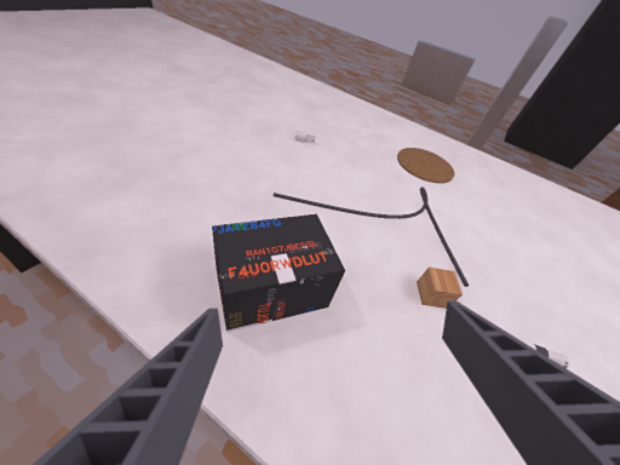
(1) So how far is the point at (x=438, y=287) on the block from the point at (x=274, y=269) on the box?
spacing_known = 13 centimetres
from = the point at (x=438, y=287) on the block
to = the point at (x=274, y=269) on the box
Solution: 13 centimetres
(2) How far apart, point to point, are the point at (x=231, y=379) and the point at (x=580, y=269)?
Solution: 35.7 centimetres
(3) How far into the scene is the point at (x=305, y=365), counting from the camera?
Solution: 17.9 centimetres
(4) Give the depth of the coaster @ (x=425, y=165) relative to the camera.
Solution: 37.9 centimetres
